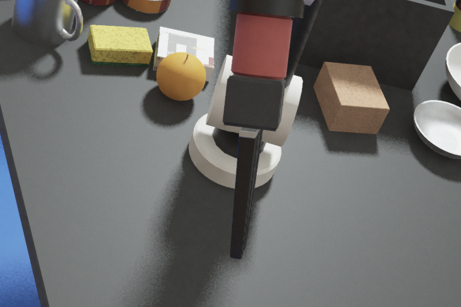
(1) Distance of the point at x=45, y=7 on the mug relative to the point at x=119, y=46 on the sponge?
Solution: 0.12 m.
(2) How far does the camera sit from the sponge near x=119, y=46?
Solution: 1.28 m.
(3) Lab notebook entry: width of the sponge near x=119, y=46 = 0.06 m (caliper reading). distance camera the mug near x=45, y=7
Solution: 1.2 m.
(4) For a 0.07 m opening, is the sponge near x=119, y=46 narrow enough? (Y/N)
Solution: Y.
